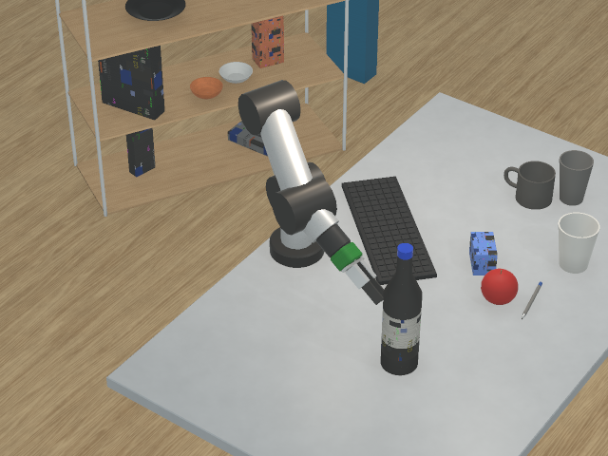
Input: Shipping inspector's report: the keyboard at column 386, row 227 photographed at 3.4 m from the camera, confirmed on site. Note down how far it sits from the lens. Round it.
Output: 3.4 m
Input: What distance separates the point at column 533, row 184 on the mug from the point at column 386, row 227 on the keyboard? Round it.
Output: approximately 0.3 m
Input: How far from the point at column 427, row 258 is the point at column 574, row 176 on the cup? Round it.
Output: approximately 0.4 m
